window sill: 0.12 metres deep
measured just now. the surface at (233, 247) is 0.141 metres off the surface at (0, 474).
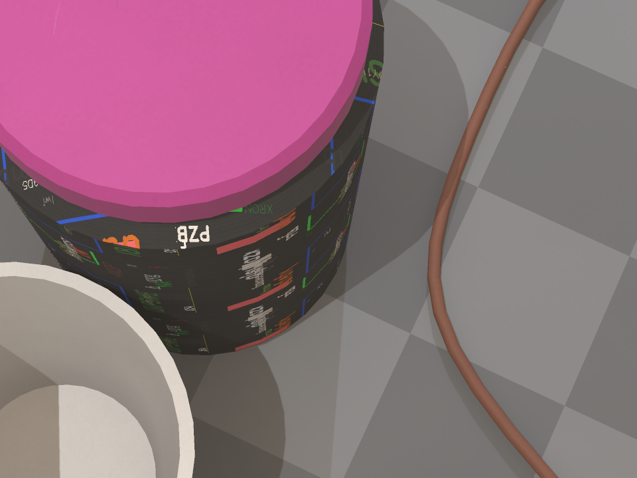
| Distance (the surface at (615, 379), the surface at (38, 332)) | 0.154 metres |
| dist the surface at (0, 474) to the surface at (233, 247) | 0.141 metres |
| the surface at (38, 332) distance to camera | 0.343 metres |
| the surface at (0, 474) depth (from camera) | 0.381 metres |
